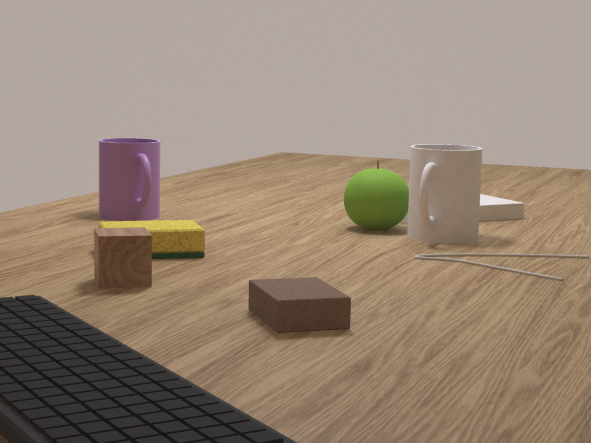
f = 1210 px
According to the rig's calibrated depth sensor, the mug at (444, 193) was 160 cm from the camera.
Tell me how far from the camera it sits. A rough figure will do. 160 cm
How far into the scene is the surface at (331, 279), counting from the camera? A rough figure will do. about 135 cm
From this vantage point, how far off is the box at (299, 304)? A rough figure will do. about 110 cm
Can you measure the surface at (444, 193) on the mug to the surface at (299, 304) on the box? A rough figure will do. about 55 cm
